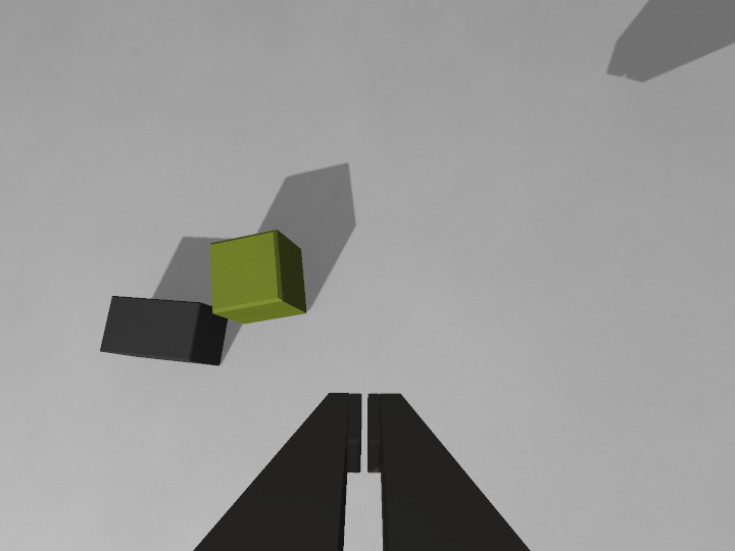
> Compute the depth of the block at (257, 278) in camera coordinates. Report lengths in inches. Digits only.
6.8
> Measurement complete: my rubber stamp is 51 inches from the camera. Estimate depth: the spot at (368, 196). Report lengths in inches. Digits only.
7.8
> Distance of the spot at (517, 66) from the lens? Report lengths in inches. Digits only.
7.8
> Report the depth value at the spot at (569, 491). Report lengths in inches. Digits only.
6.2
